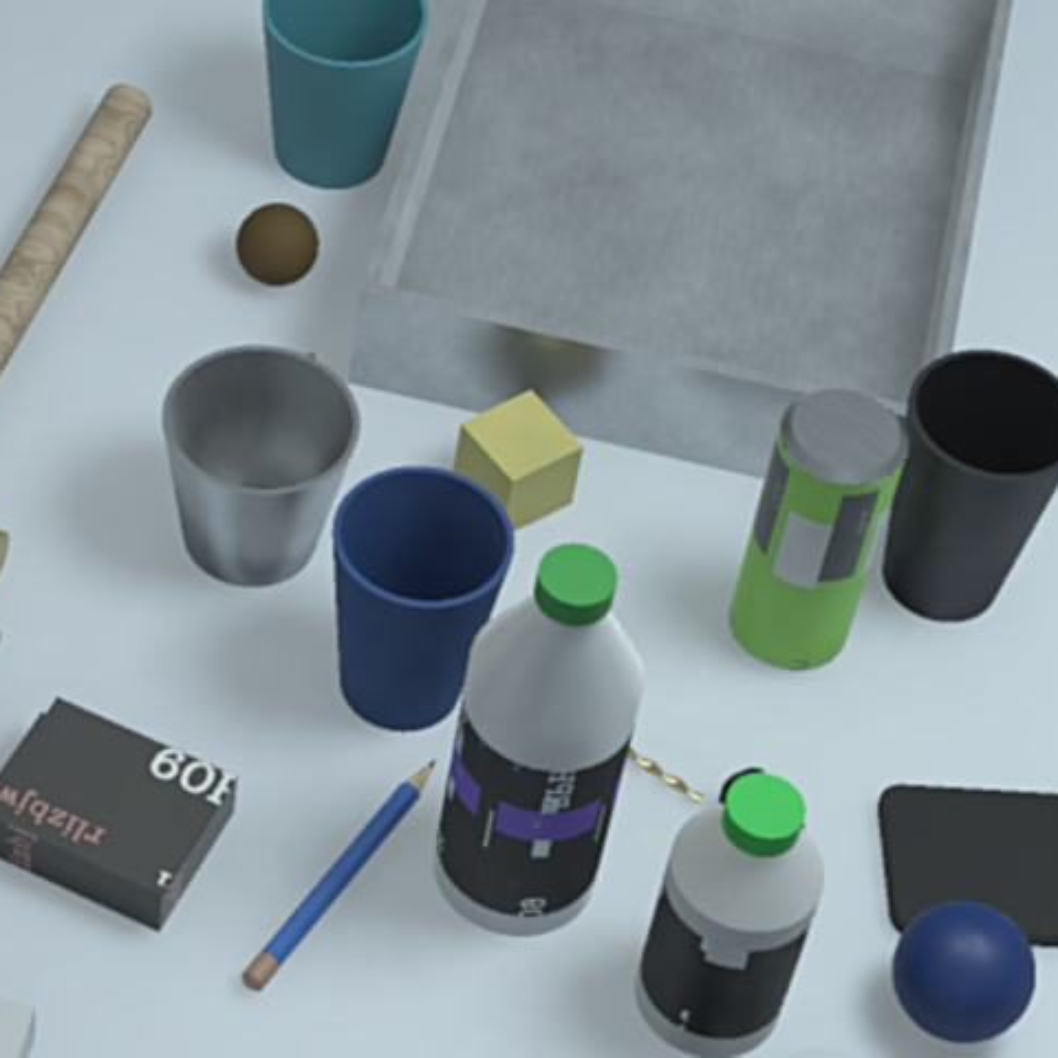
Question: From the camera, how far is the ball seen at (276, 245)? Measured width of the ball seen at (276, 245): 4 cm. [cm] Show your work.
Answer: Physical span = 4.0 cm, as given
Endpoints: (236, 244), (318, 244)
Span in pixels = 318 - 236 = 82 px
Focal length ~ 3420 px
Distance = focal length * physical span / span in pixels = 3420 * 4.0 / 82 = 166.8 cm
